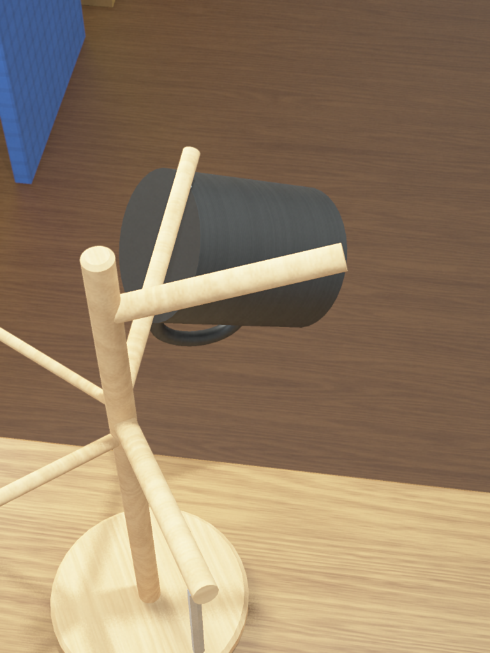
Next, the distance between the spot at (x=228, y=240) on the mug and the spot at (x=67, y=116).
65.2 inches
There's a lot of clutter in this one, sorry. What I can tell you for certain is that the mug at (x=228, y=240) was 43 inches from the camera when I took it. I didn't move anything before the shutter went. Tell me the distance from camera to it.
43 inches
